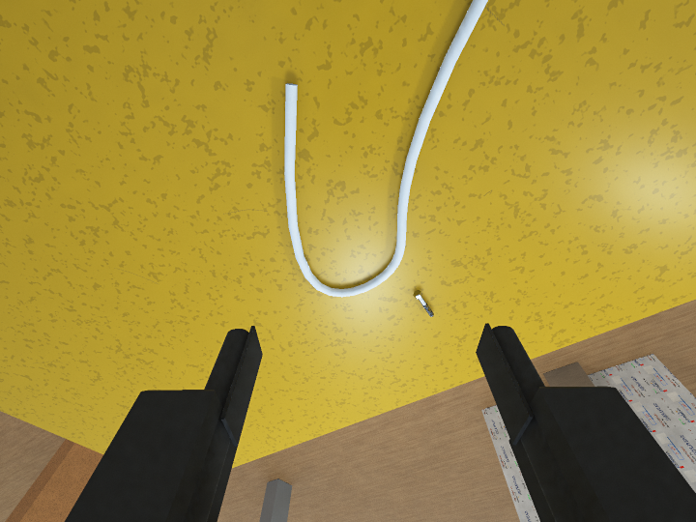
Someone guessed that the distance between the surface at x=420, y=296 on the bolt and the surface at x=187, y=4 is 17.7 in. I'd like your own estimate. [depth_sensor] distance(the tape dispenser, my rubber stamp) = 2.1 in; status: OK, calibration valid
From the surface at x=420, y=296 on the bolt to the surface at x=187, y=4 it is 8.8 in.
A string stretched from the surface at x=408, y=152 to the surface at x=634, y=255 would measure 7.4 in.
